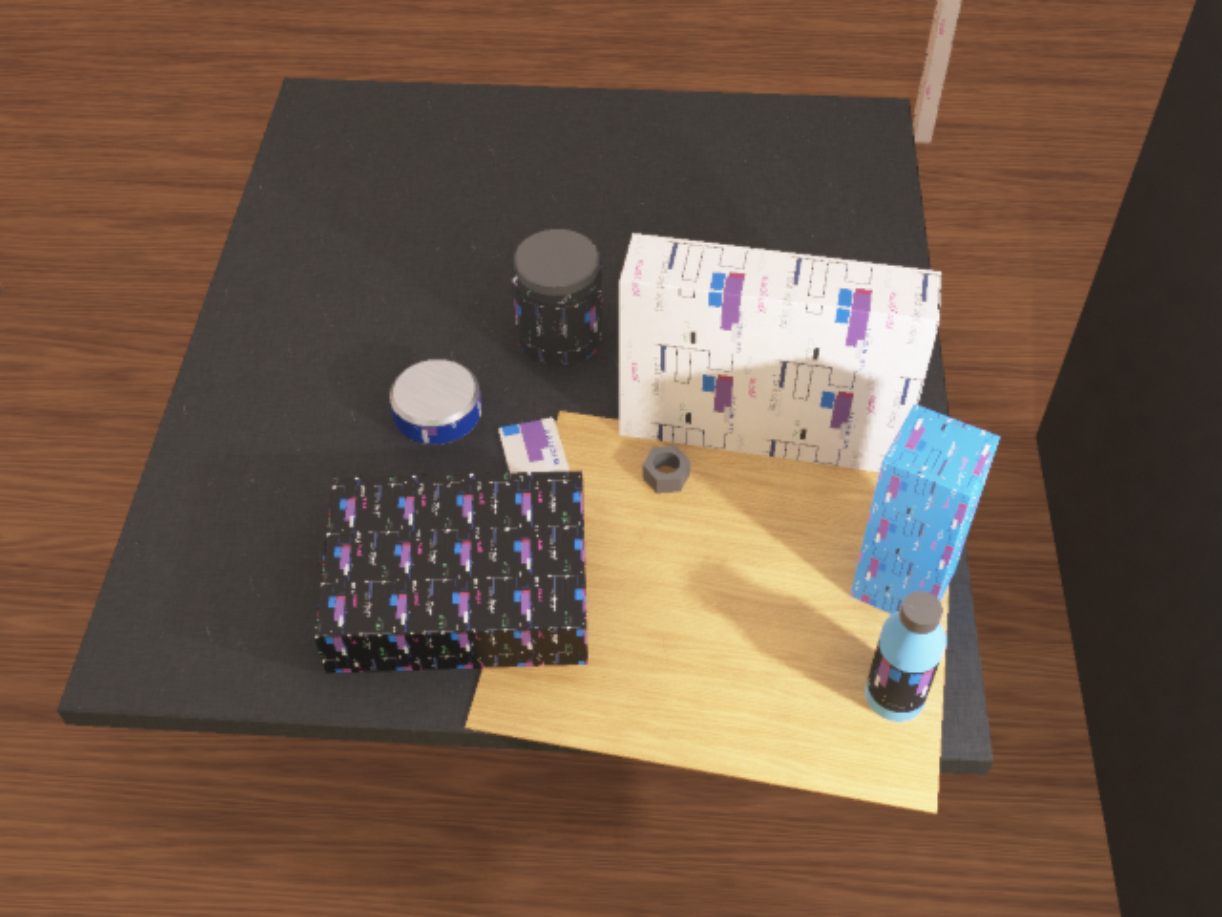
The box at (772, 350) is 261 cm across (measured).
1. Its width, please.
About 261 millimeters, going by the photo. Is 261 cm a typo?
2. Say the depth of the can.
1273 millimeters
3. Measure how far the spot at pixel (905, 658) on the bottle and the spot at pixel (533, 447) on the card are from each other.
421 millimeters
